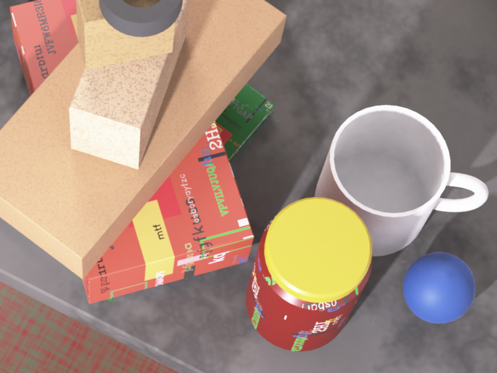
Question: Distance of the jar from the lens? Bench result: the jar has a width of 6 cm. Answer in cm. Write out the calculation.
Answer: Actual size = 6.0 cm, as given
Edge pixels: (256, 253), (359, 295)
Size in the image = sqrt((359 - 256)^2 + (295 - 253)^2) = 111 px
Focal length ≈ 1520 px
Distance = focal length * actual size / size in the image = 1520 * 6.0 / 111 = 82.2 cm
